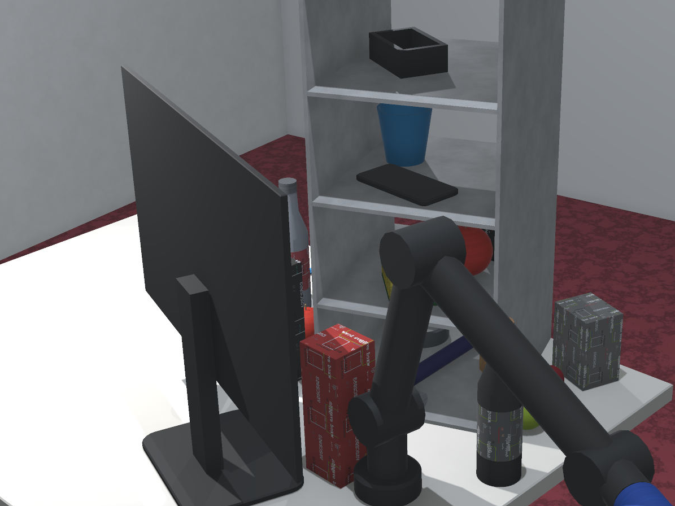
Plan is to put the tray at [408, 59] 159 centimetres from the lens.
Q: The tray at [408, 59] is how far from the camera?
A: roughly 168 centimetres
